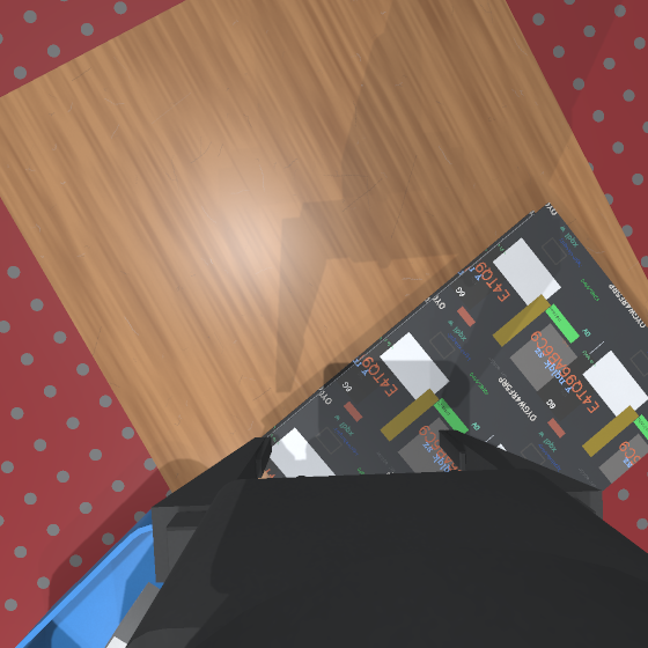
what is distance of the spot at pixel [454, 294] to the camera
The camera depth at the spot at pixel [454, 294] is 5.5 inches.
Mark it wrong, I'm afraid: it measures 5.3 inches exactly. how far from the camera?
Seen from the camera, the spot at pixel [454, 294] lies at a depth of 5.3 inches.
